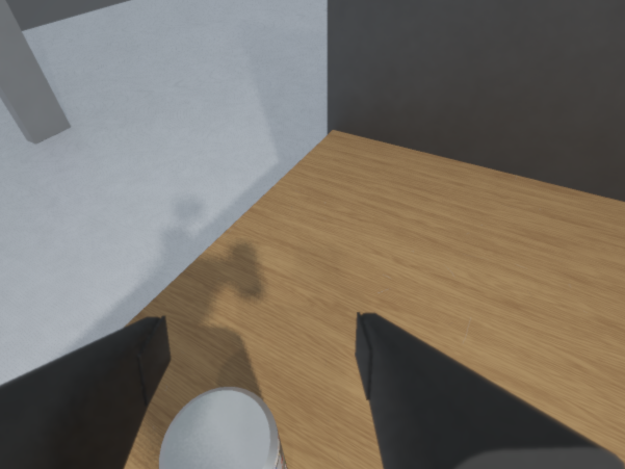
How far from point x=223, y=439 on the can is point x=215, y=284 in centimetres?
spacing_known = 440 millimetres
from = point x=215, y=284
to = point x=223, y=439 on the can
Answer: 44 centimetres.
